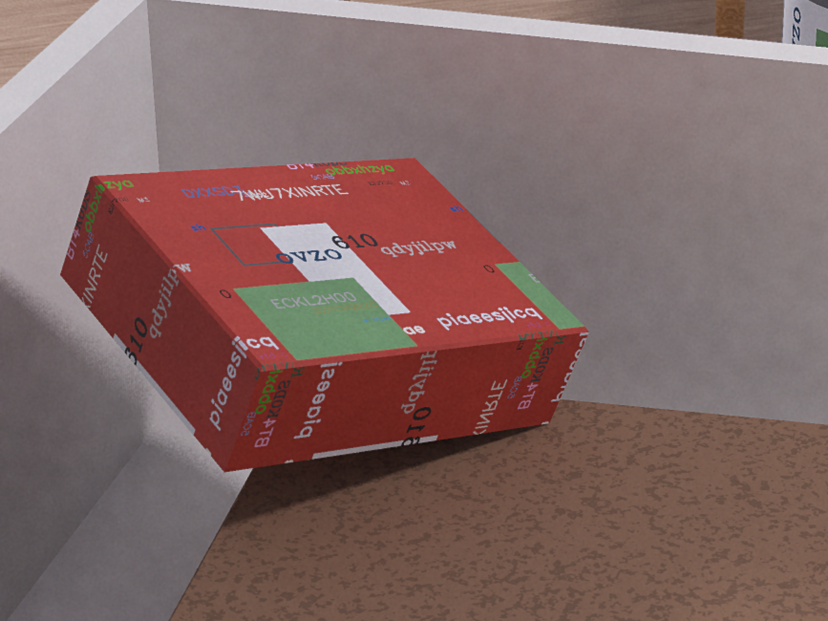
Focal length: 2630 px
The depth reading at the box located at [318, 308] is 56.4 cm.
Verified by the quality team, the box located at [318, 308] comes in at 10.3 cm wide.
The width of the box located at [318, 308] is 10.3 cm.
